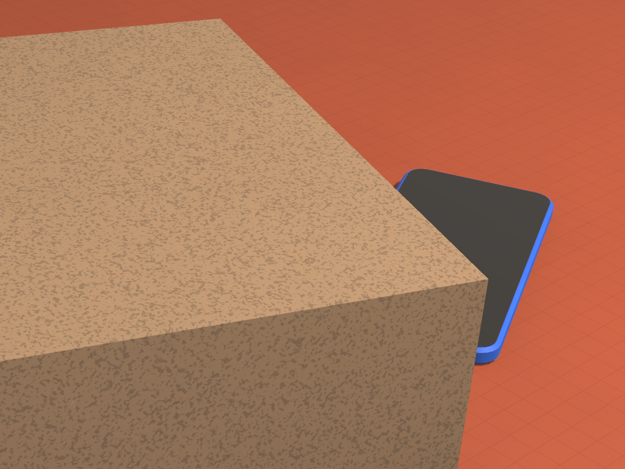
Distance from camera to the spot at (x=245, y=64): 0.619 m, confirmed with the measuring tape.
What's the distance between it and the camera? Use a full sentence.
The z-distance from the camera to the spot at (x=245, y=64) is 0.619 m.

